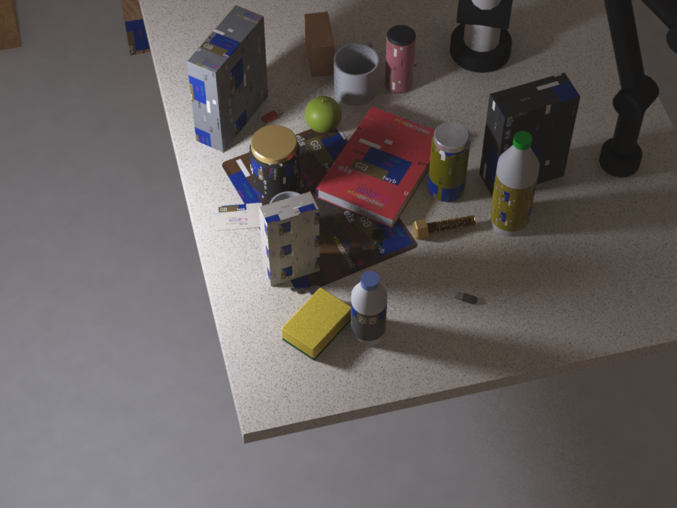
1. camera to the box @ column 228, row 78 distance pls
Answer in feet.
8
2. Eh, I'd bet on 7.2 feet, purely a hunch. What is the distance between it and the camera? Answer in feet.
8
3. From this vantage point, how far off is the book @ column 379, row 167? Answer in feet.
8.2
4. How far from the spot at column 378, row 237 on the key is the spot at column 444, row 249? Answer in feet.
0.4
